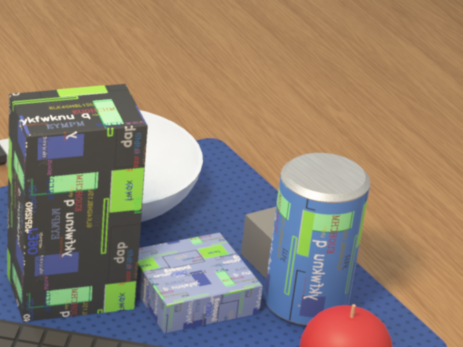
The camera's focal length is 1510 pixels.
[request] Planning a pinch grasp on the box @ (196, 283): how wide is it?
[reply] 8.9 centimetres
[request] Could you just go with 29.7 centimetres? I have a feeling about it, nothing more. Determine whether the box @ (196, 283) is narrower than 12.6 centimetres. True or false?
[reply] true
